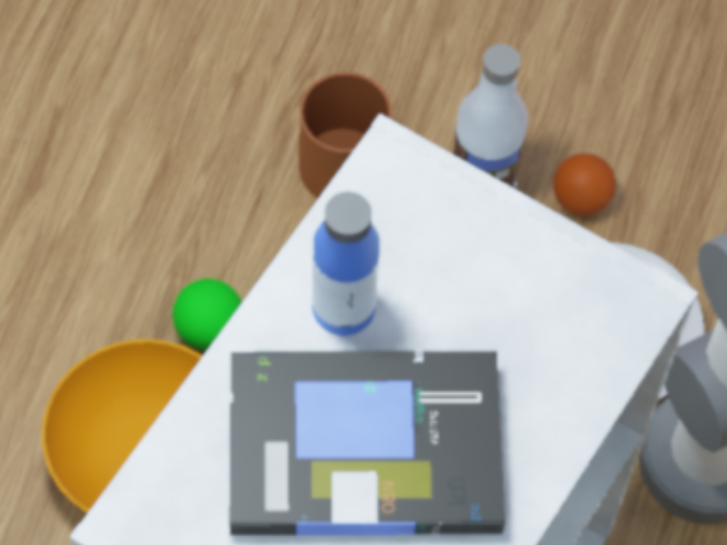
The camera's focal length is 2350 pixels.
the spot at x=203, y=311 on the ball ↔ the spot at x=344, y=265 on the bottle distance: 0.56m.
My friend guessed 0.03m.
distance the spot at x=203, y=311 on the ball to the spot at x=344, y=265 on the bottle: 0.56m.
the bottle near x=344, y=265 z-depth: 1.47m.
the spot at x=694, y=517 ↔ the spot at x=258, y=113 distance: 0.55m.
